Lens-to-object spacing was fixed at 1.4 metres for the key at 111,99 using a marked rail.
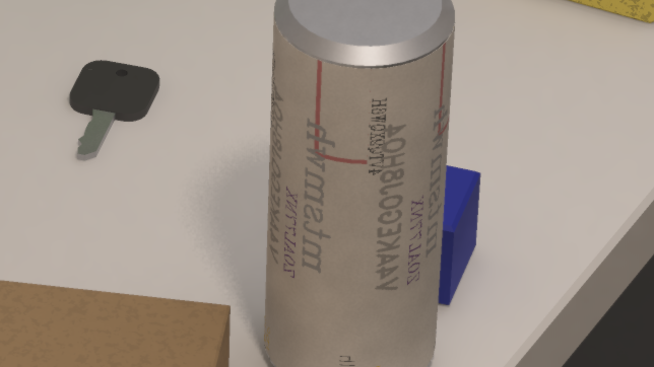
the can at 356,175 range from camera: 1.2 metres
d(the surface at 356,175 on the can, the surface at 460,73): 0.2 metres
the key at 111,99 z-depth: 1.4 metres
